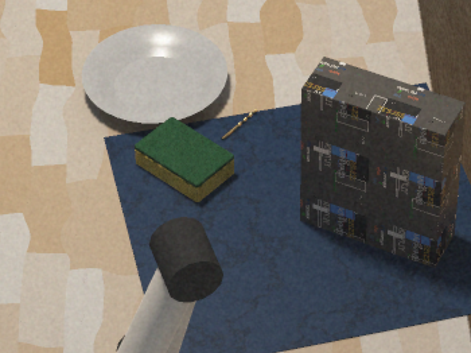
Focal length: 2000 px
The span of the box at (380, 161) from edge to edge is 0.18m.
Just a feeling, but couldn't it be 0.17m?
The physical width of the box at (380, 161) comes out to 0.18m.
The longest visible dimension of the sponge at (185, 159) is 0.11m.
